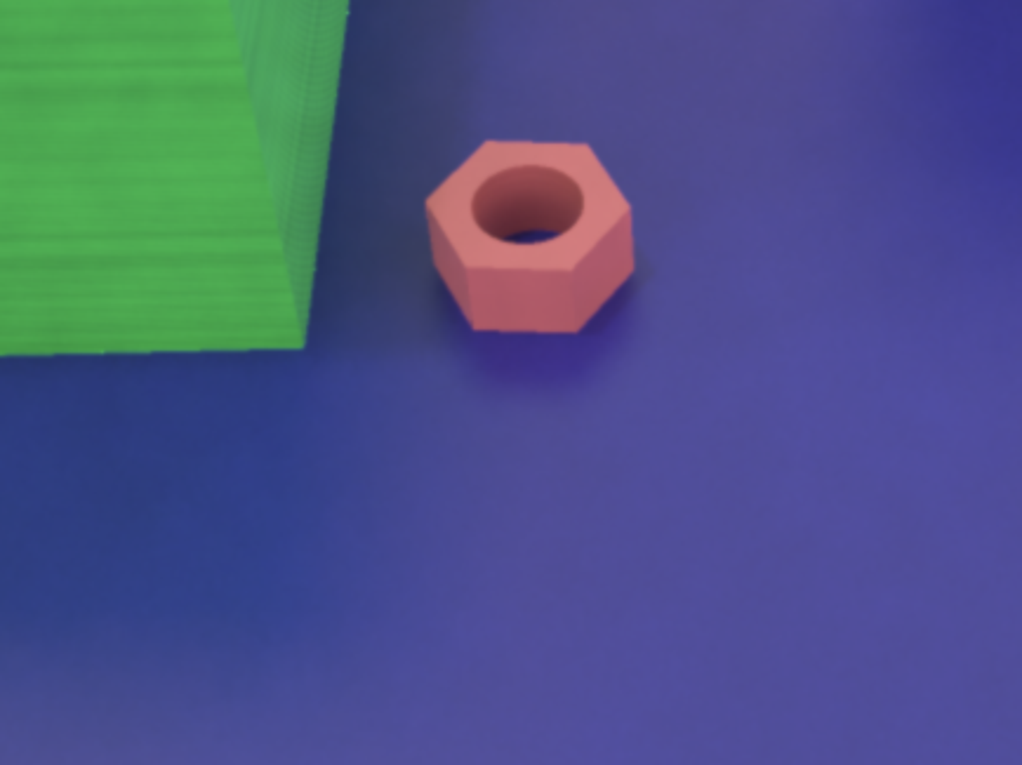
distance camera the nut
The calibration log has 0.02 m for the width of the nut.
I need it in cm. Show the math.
Physical size = 2.0 cm (as stated)
Endpoints: (432, 236), (629, 236)
Apparent size = 629 - 432 = 197 px
Focal length ≈ 2340 px
Depth = focal length · physical size / apparent size = 2340 · 2.0 / 197 = 23.8 cm
